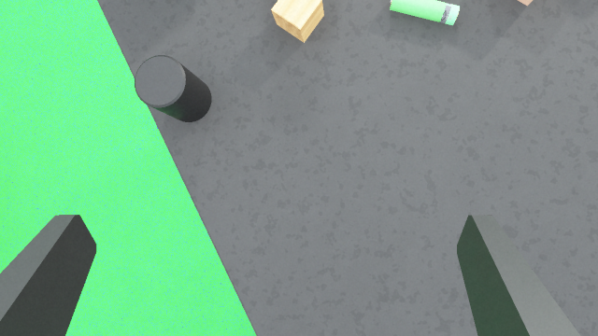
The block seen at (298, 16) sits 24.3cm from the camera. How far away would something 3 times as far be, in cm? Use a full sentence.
It works out to 72.9cm.

